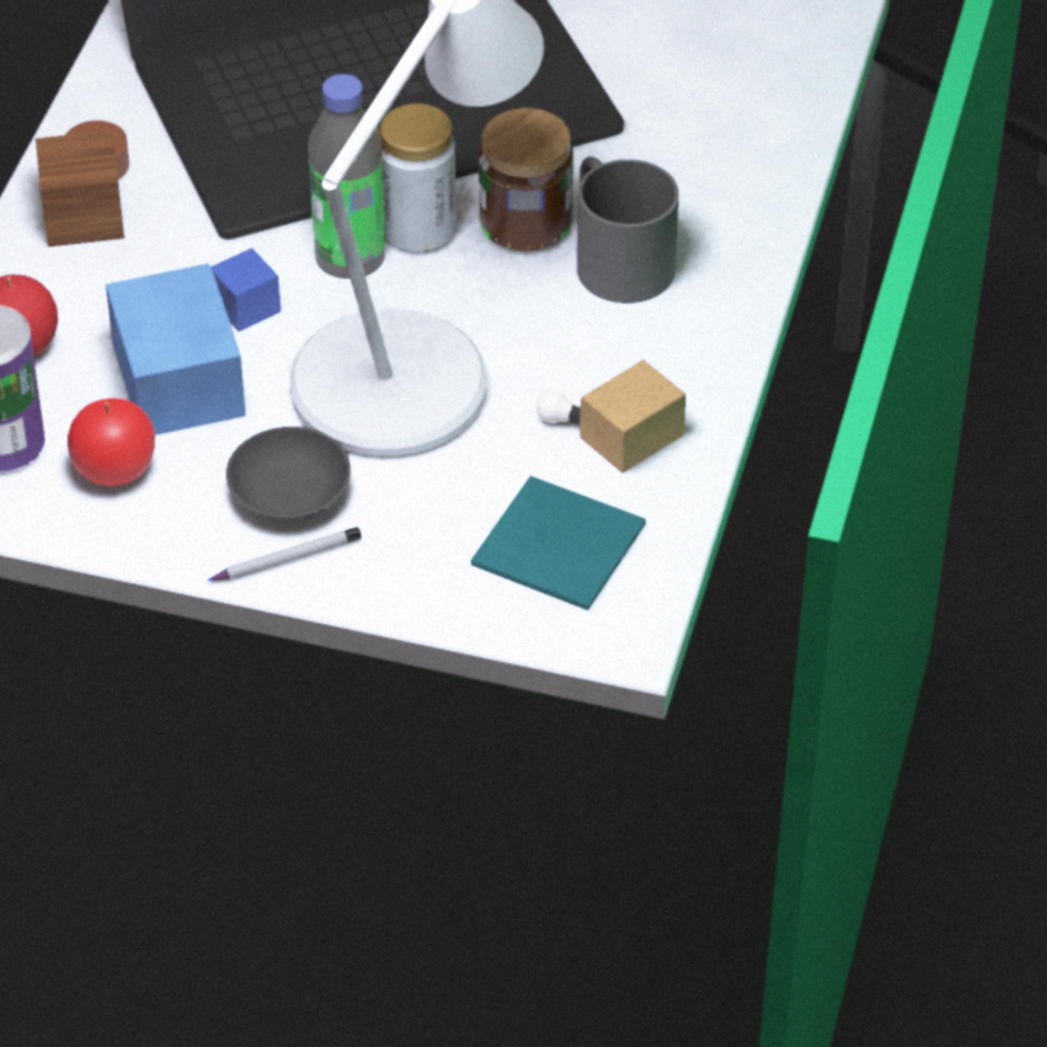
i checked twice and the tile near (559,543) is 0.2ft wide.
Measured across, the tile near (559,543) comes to 0.2ft.
